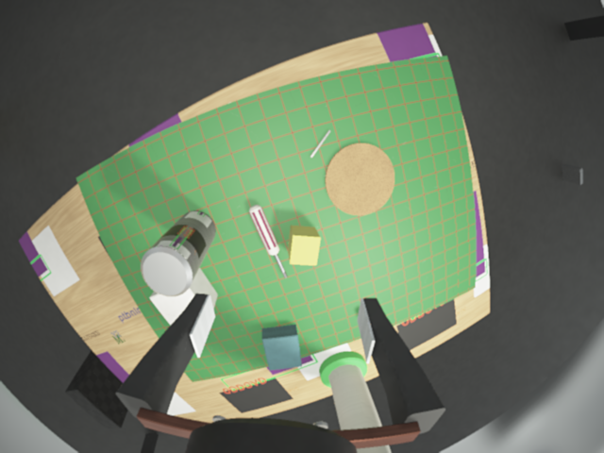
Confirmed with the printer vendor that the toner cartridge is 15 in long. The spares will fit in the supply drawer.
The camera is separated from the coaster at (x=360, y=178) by 13.9 in.
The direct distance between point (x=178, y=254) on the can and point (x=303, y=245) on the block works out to 6.1 in.
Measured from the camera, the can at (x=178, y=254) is 8.8 in away.
